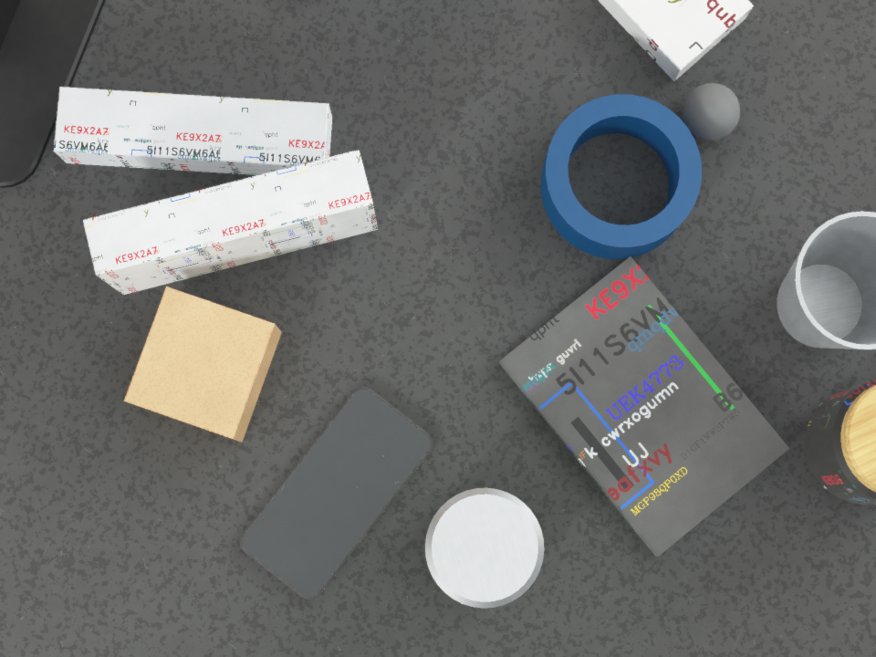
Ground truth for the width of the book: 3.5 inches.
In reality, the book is 3.5 inches wide.
